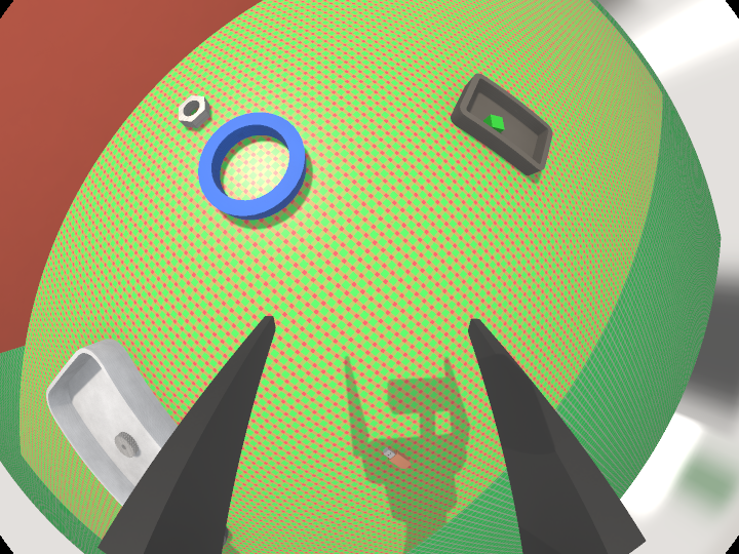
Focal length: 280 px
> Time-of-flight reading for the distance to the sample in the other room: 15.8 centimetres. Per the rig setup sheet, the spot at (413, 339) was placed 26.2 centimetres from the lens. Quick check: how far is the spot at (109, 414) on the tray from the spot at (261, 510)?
22.5 centimetres
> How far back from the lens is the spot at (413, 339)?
26.2 centimetres
